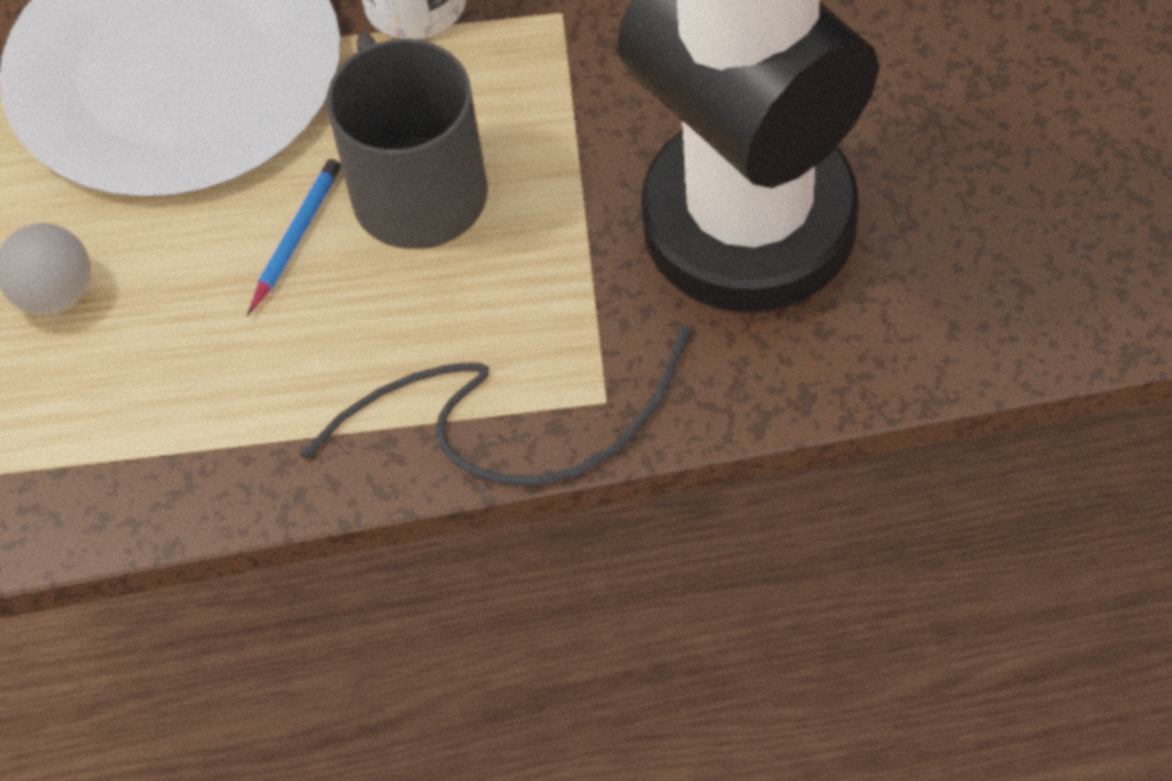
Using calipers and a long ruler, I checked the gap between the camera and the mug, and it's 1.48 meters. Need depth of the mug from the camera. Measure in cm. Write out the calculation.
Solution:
Distance = 148.0 cm (given)
There's nothing to calculate: the depth is 148.0 cm.
